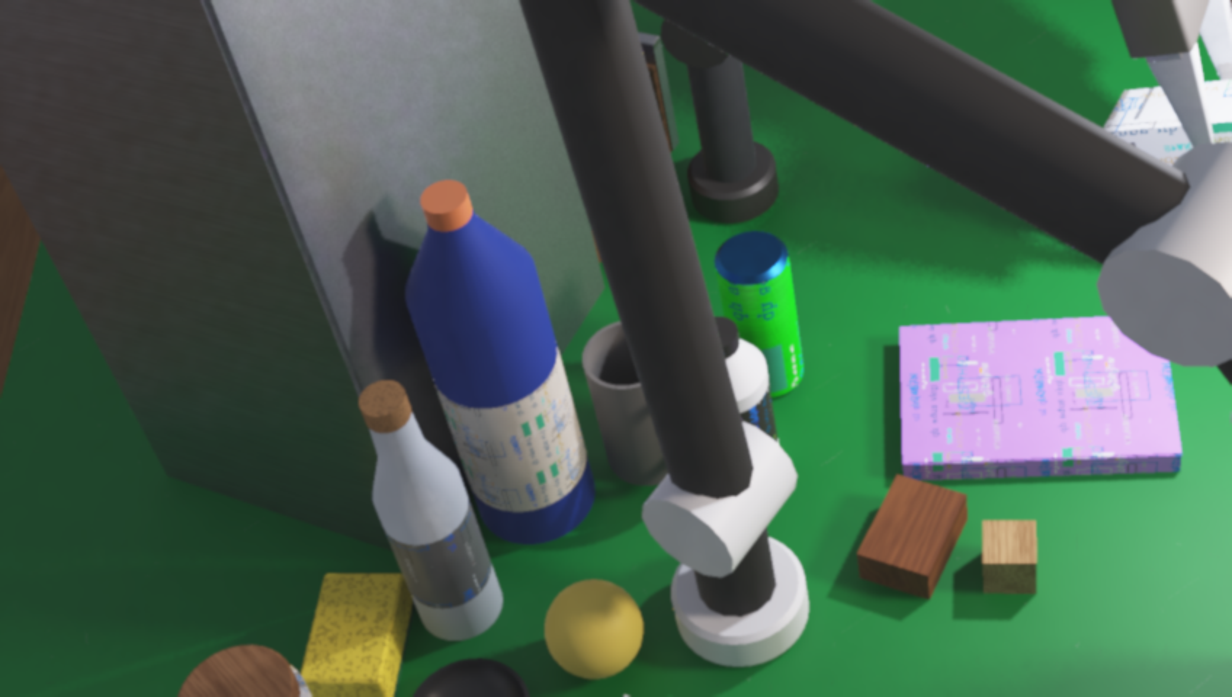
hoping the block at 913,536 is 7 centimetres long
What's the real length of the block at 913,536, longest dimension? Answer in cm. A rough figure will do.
The overall length of the block at 913,536 works out to 8 centimetres.
